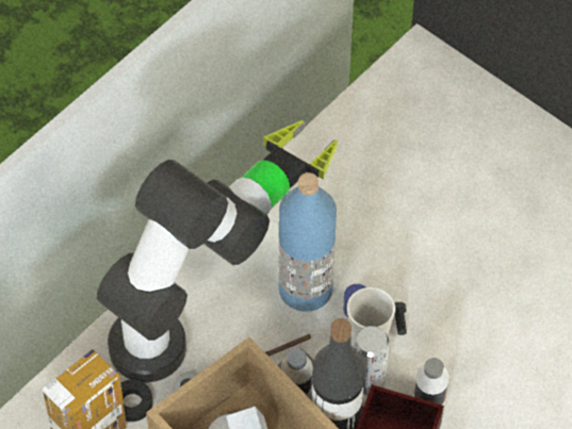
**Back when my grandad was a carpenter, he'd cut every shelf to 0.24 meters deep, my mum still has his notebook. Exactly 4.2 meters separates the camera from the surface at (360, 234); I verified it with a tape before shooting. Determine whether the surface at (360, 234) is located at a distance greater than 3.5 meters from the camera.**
yes

